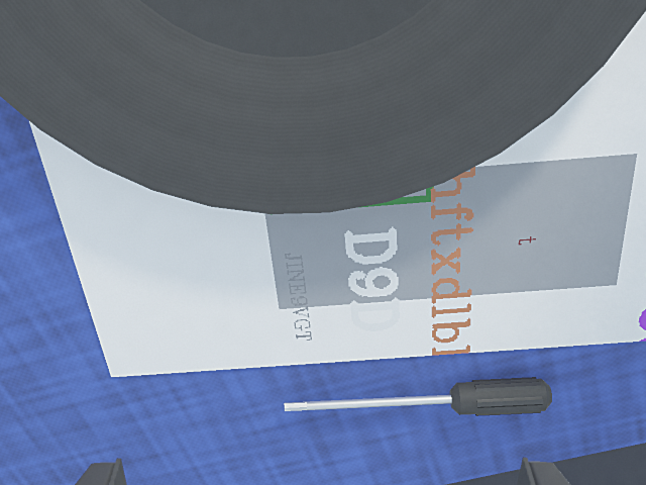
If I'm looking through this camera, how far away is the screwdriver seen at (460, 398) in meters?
Roughly 0.312 metres from the viewpoint.
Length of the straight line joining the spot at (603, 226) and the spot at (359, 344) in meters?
It comes to 0.107 metres.
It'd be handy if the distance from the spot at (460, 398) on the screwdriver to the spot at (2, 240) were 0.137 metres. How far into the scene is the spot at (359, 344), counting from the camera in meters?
0.31 metres, roughly.
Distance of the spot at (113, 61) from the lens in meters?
The depth is 0.233 metres.
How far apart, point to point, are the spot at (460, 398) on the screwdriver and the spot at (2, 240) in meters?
It's about 0.197 metres.
